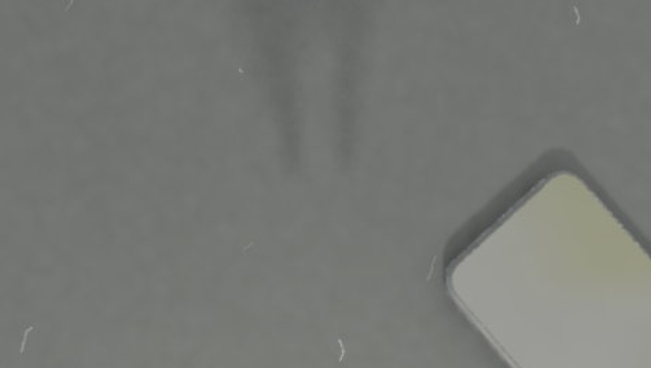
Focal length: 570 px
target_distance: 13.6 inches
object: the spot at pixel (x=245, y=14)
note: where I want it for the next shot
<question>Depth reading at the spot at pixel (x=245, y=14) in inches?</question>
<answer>9.9 inches from the camera.</answer>
